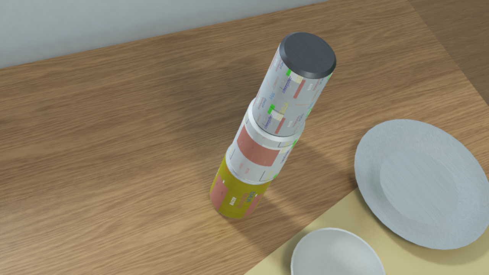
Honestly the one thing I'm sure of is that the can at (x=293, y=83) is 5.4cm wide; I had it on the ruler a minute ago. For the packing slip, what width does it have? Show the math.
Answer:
Physical span ≈ 5.4 cm, as given
Answer: 5.4 cm
